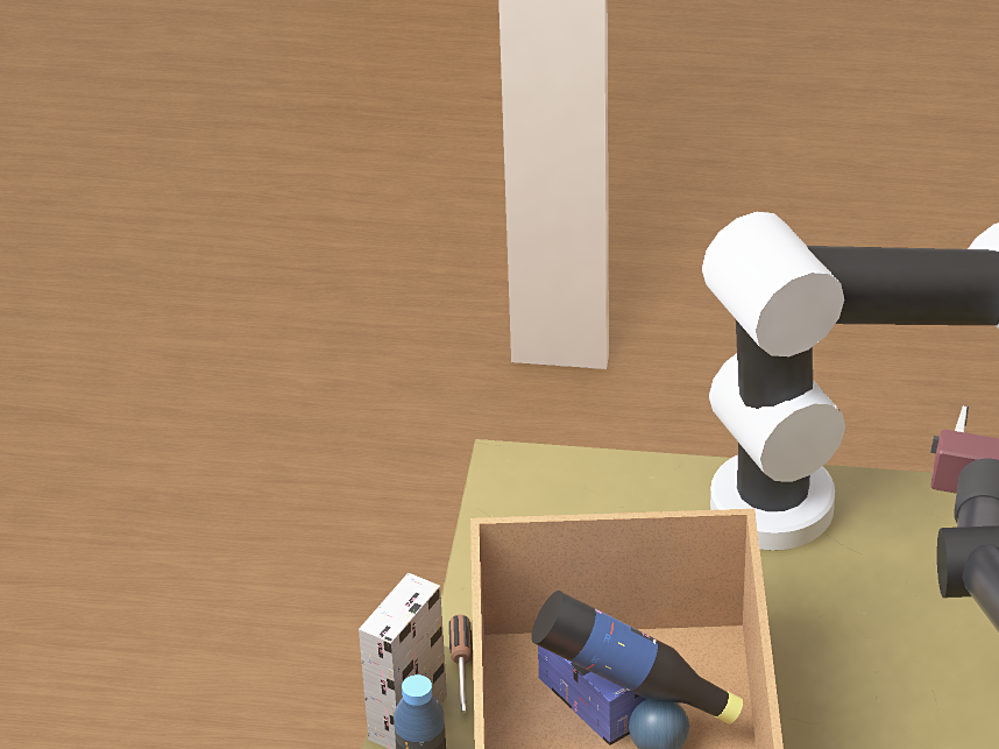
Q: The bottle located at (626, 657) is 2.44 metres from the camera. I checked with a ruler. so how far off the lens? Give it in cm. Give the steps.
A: Depth = 244.0 cm (your figure)
So the depth is 244.0 cm.
